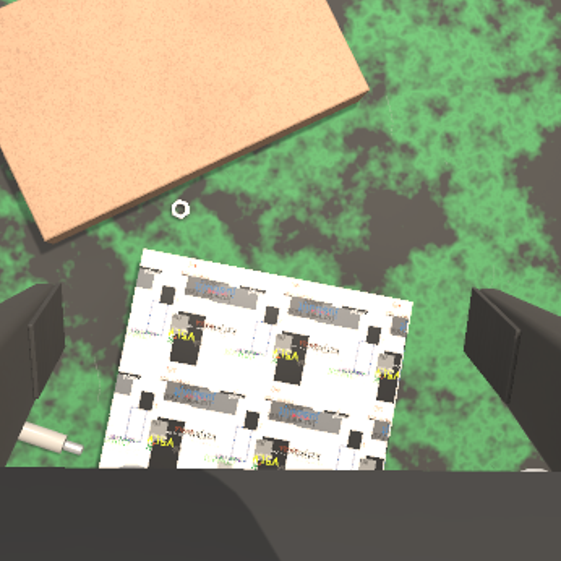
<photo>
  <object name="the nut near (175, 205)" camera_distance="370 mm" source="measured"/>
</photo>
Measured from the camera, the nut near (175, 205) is 370 mm away.
